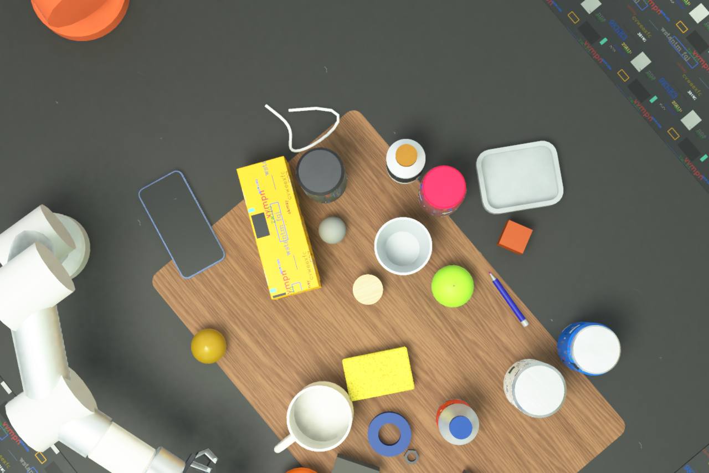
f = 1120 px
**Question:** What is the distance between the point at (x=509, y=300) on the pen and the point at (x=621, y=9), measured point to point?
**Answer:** 0.95 meters

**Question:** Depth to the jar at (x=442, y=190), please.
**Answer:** 1.51 meters

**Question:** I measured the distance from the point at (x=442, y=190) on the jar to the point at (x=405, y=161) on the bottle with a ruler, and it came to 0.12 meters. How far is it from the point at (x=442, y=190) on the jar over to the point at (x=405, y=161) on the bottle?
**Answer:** 0.12 meters

